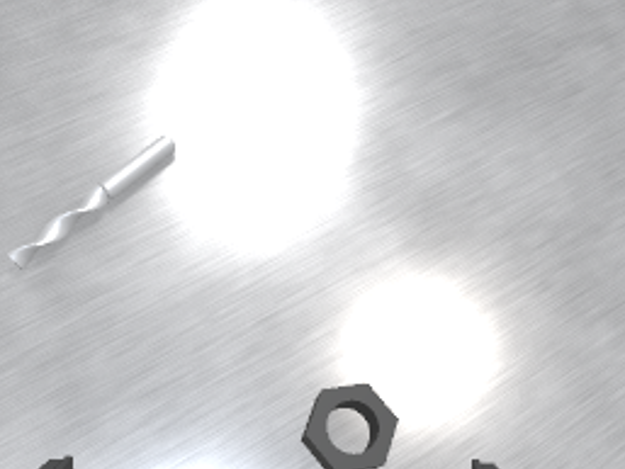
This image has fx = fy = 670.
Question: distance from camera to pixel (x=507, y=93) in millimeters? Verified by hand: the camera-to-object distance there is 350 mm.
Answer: 350 millimeters

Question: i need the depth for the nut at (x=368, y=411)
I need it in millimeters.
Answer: 260 millimeters

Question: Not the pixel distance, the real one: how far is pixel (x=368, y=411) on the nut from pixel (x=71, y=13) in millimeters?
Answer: 237 millimeters

